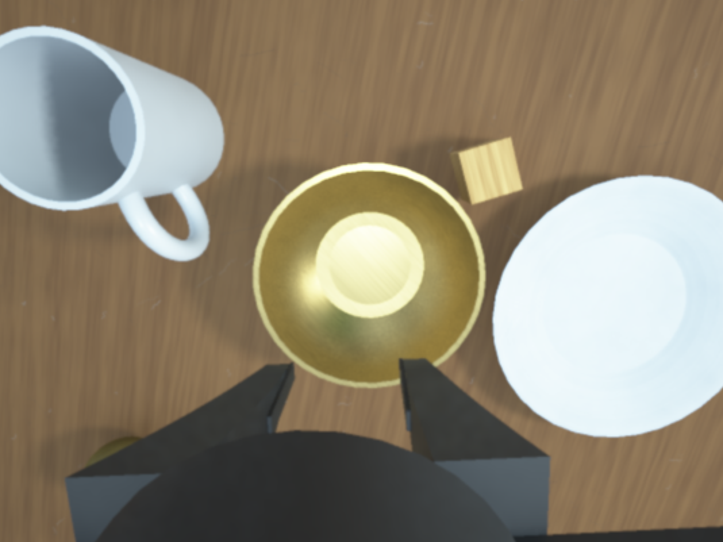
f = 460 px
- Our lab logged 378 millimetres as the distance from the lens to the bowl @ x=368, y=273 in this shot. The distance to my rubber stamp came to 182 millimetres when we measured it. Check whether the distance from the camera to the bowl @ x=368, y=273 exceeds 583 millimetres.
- No.
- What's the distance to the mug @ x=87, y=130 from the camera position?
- About 327 millimetres.
